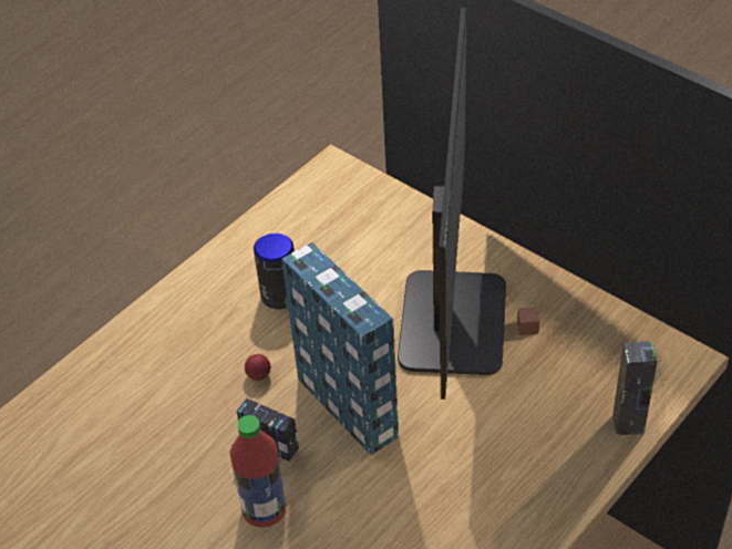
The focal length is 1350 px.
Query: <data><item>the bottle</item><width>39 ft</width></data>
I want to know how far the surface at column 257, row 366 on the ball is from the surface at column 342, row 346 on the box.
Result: ~0.8 ft
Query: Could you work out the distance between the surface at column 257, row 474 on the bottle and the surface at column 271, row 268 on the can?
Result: ~1.4 ft
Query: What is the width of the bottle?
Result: 39 ft can't be right. It looks like about 0.2 ft.
